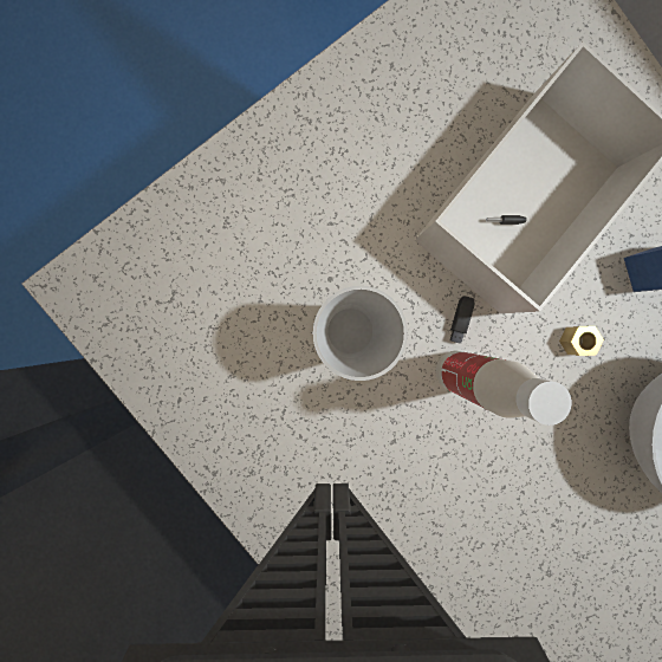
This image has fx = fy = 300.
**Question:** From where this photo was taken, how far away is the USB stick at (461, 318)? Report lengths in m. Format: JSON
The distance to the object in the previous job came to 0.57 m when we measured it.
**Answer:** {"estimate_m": 0.33}

